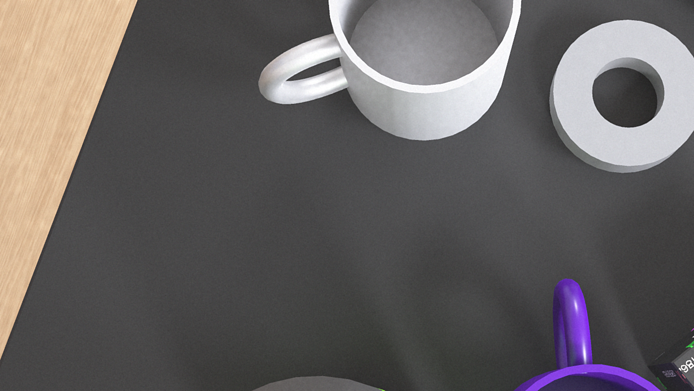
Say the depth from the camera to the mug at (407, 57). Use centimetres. About 65.2 cm.
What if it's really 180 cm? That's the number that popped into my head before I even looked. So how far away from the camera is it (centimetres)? The camera is 65.2 cm from the mug at (407, 57).
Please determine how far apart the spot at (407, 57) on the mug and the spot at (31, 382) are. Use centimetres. My estimate is 22.6 cm.
